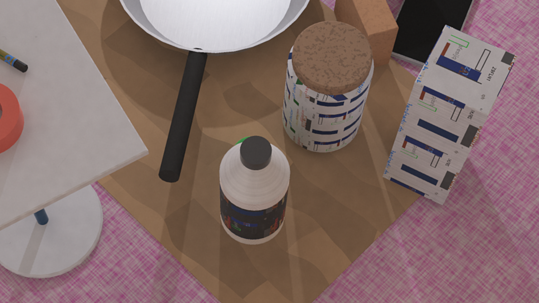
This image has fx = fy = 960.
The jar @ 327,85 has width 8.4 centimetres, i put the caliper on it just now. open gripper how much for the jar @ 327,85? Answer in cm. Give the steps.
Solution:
Actual size = 8.4 cm (your figure)
Answer: 8.4 cm
